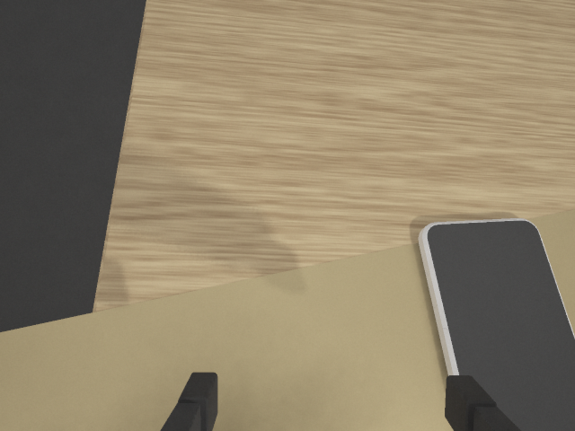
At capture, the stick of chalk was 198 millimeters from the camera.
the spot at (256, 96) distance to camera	249 millimeters
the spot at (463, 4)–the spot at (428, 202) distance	167 millimeters
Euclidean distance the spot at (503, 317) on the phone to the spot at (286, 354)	109 millimeters
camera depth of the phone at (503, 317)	207 millimeters
